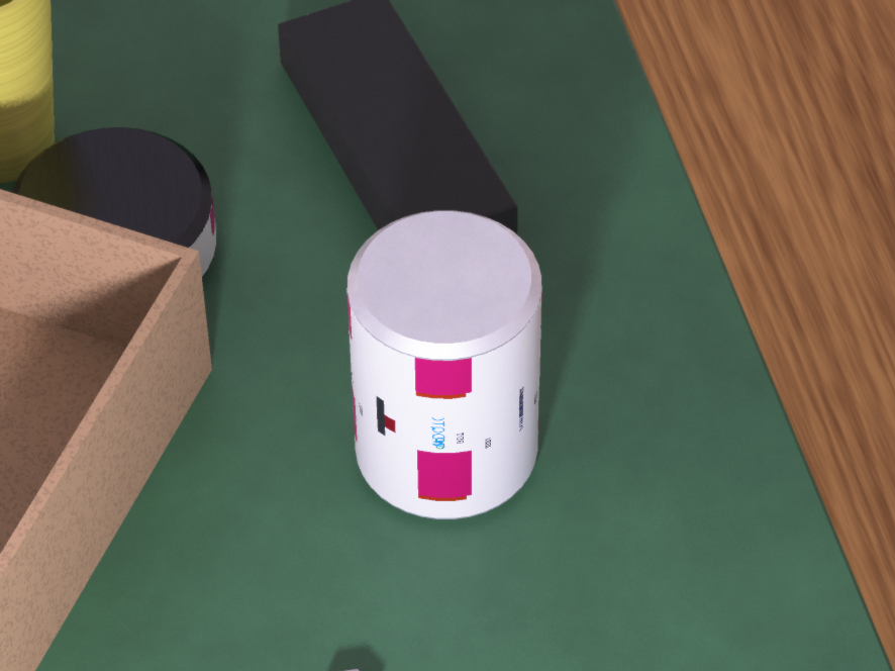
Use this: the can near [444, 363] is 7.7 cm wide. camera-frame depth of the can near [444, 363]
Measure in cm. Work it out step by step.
True size ≈ 7.7 cm (your figure)
Opposite edges: (351, 364), (539, 364)
Apparent size = 539 - 351 = 188 px
Focal length ≈ 3000 px
Distance from the camera = focal length * true size / apparent size = 3000 * 7.7 / 188 = 122.9 cm
